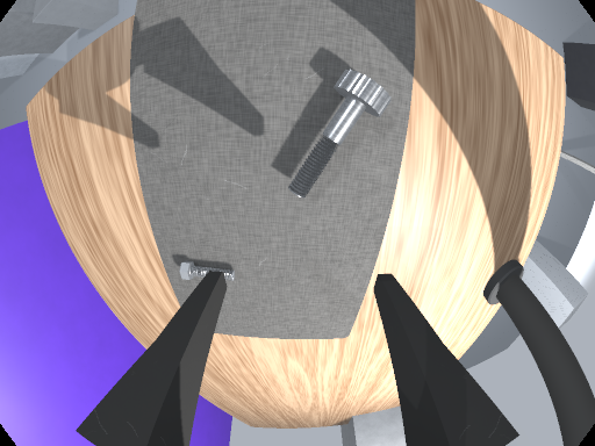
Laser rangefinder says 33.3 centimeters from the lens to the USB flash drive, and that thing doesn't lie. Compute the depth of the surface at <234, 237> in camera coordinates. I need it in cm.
21.1 centimeters.

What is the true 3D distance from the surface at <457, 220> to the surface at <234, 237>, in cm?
24.1 centimeters.

